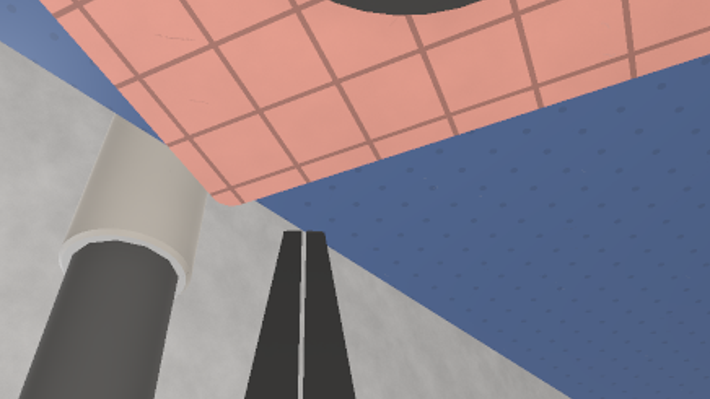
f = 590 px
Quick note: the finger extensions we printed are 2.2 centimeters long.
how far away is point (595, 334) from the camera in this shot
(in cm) The depth of point (595, 334) is 51 centimeters.
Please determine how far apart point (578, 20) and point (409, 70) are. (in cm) A straight line from point (578, 20) to point (409, 70) would be 8 centimeters long.
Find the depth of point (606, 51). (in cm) The distance between the lens and point (606, 51) is 30 centimeters.
